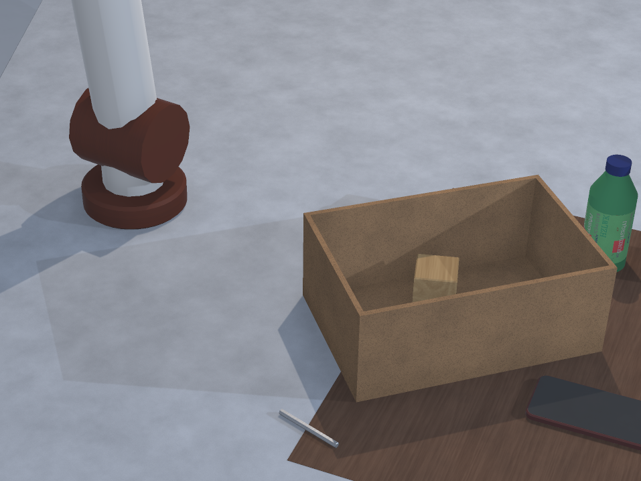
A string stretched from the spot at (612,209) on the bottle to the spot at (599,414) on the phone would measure 1 foot.
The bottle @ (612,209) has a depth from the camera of 5 feet.
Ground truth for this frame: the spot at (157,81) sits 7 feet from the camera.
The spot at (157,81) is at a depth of 7 feet.
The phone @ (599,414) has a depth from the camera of 5 feet.
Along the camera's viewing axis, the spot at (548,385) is 5 feet out.
